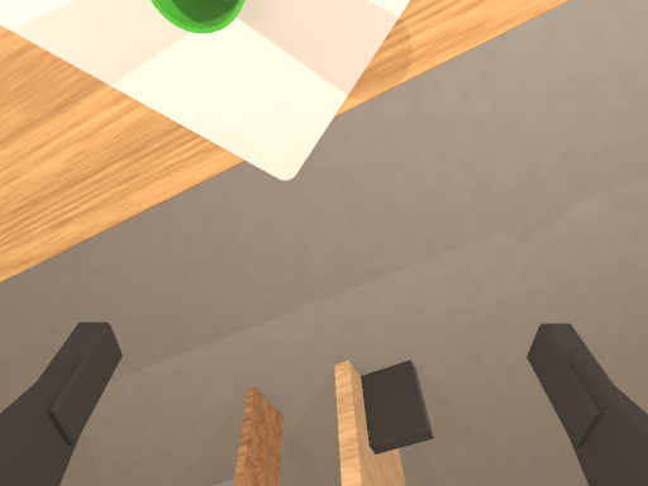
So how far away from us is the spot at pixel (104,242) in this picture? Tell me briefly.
127.3 centimeters.
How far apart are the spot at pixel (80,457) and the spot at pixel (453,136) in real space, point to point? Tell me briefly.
Somewhere around 226.6 centimeters.
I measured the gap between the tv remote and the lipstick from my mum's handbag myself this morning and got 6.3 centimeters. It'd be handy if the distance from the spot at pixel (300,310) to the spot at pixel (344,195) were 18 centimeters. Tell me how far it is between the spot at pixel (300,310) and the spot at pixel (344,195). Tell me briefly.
Close to 49.5 centimeters.
